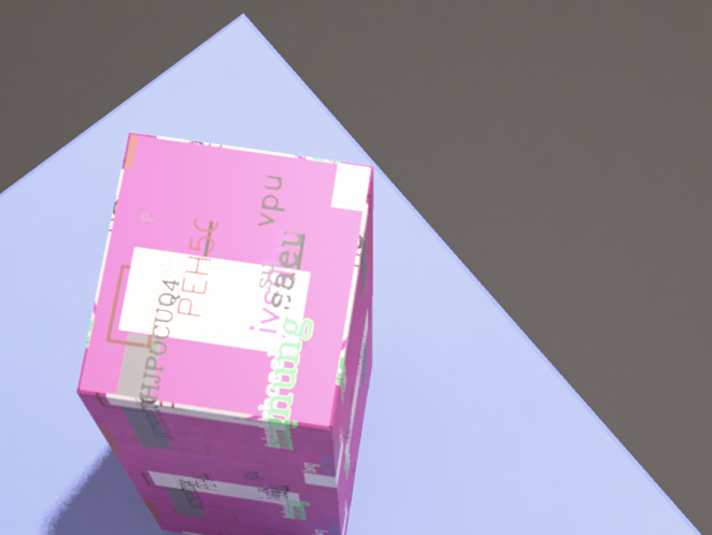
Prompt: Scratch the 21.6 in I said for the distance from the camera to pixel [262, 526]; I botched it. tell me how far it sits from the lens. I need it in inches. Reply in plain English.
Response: I'd estimate 26.3 in.

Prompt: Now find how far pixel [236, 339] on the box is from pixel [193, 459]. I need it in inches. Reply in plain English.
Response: It comes to 2.9 in.

